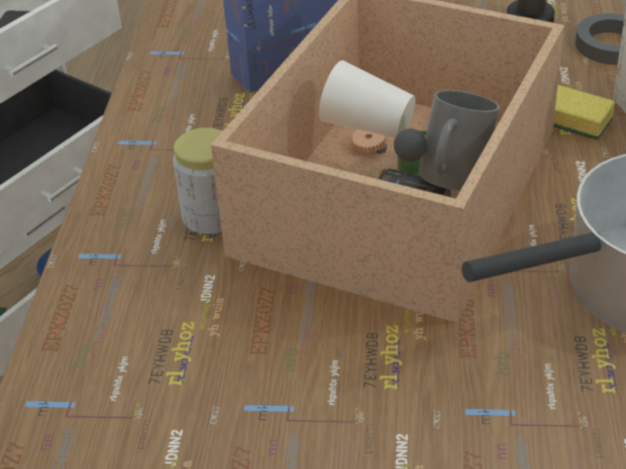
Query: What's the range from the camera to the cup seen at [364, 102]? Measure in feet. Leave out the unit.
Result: 4.5
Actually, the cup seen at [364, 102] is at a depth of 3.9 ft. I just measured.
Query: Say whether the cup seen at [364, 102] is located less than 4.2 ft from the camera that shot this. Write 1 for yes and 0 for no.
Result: 1
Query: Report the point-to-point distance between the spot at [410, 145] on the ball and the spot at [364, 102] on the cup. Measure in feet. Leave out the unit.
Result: 0.3
